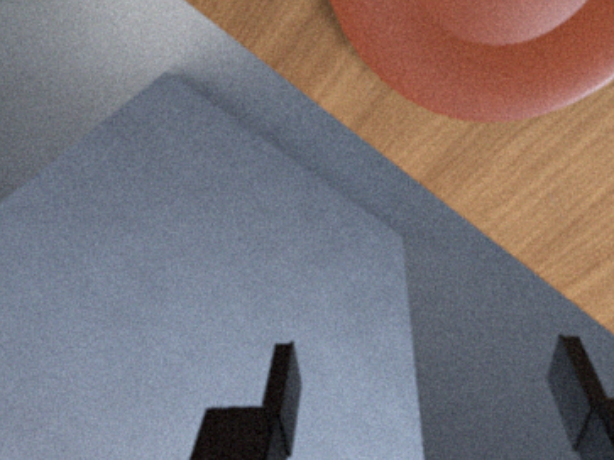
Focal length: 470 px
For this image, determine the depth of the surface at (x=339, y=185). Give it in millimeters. approximately 1080 mm
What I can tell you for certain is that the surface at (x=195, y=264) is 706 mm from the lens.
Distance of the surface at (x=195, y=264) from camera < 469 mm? no
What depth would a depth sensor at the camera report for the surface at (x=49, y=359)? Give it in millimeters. approximately 505 mm
